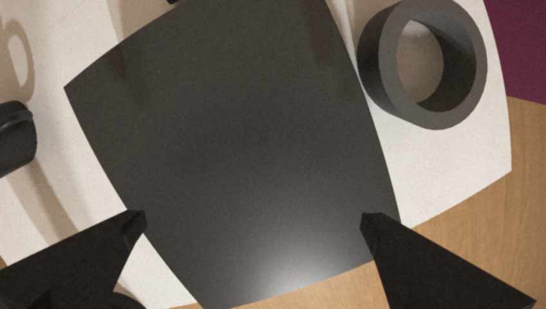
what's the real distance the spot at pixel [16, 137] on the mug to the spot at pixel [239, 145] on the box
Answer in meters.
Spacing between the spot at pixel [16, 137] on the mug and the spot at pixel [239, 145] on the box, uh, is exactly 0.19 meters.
0.19 meters
